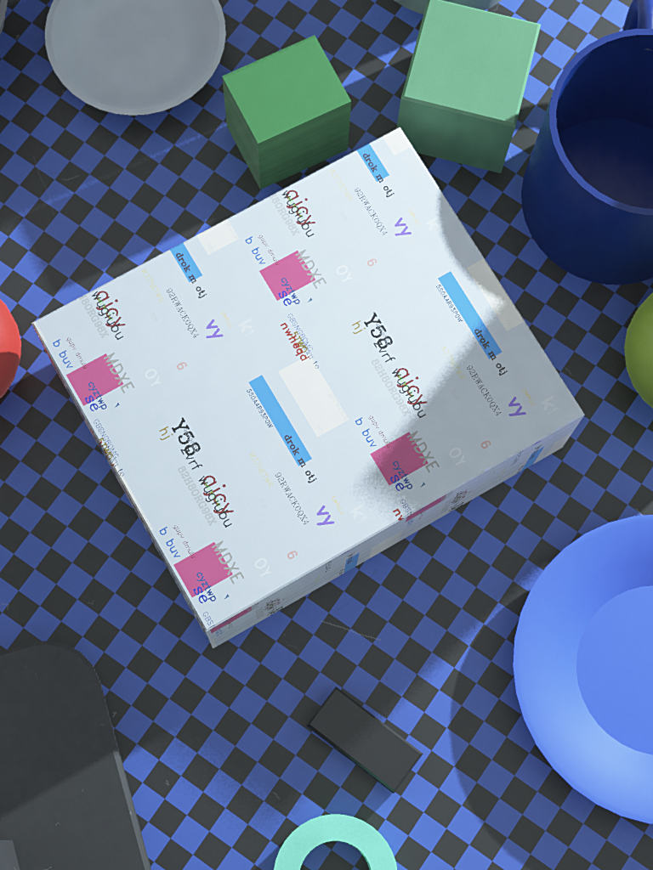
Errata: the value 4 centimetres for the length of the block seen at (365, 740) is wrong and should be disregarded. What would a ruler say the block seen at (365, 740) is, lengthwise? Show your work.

Distance ≈ 70.8 cm
Edge pixels: (320, 706), (408, 773)
Span in the image = √((408 - 320)² + (773 - 706)²) = 111 px
Focal length ≈ 1570 px
Real span = distance · span in the image / focal length = 70.8 · 111 / 1570 = 5.0 cm
